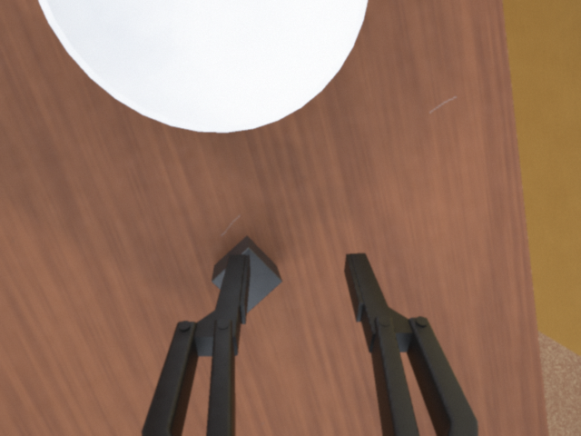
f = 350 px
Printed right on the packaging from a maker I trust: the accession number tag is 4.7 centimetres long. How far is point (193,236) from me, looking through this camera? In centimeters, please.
Roughly 21.6 centimetres.
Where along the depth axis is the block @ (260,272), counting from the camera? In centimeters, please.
Roughly 19.8 centimetres.
